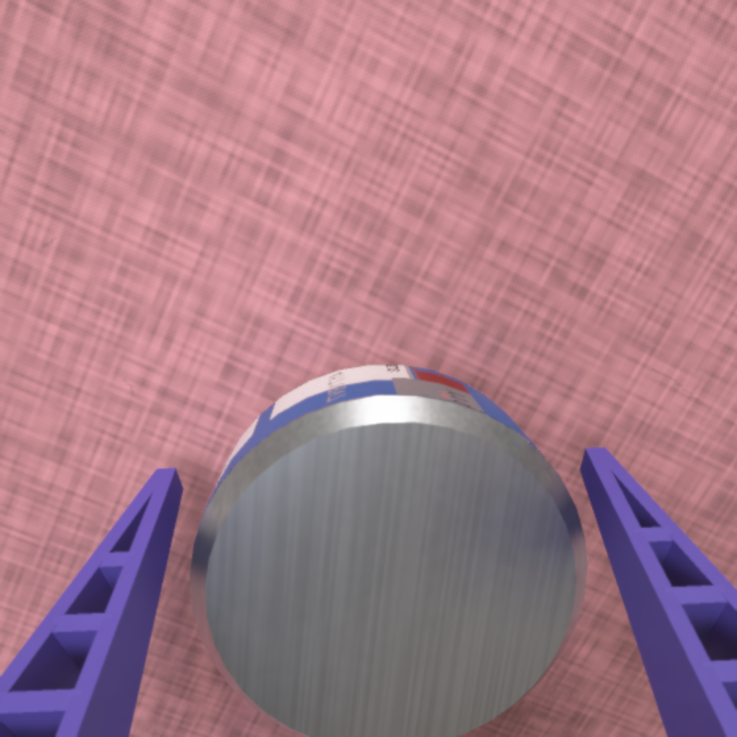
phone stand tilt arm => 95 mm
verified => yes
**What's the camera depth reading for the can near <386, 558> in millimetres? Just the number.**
123

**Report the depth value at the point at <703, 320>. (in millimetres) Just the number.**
151

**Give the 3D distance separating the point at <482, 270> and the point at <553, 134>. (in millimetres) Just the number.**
34

